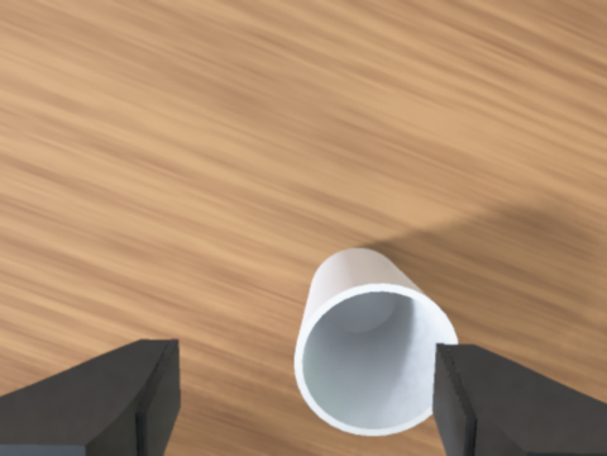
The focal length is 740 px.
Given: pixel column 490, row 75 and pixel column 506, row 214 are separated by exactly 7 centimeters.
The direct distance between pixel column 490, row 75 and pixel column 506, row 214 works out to 7 centimeters.
